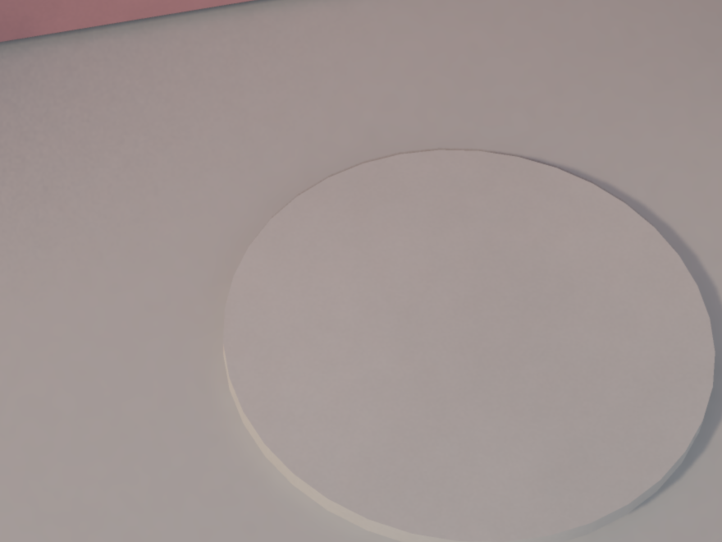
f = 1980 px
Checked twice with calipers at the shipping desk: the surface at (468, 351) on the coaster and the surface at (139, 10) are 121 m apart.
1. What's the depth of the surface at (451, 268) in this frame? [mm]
approx. 416 mm
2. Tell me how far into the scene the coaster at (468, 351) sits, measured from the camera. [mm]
approx. 402 mm
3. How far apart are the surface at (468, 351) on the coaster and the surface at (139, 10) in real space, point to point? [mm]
I think there's been a mix-up: it looks like 121 mm, not 121 m.
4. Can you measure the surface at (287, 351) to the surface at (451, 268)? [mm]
approx. 41 mm
